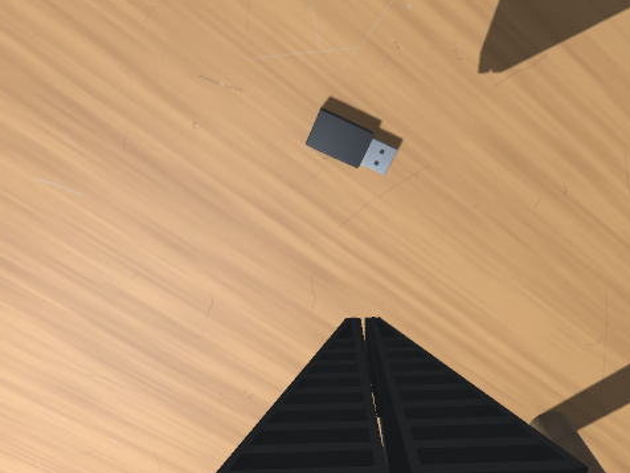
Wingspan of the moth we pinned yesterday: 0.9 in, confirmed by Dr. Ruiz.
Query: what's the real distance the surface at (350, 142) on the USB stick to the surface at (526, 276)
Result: The direct distance between the surface at (350, 142) on the USB stick and the surface at (526, 276) works out to 4.3 in.
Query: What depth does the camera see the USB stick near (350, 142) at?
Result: Along the camera's viewing axis, the USB stick near (350, 142) is 7.8 in out.
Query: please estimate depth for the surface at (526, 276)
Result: The distance between the lens and the surface at (526, 276) is 8.9 in.
